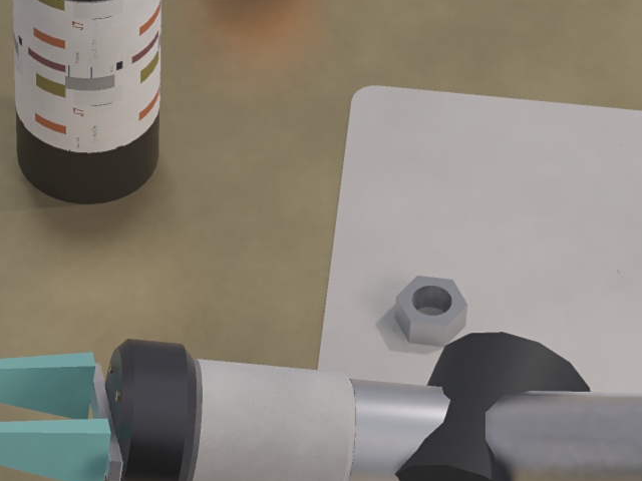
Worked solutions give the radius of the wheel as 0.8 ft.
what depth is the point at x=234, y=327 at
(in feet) About 6.8 ft
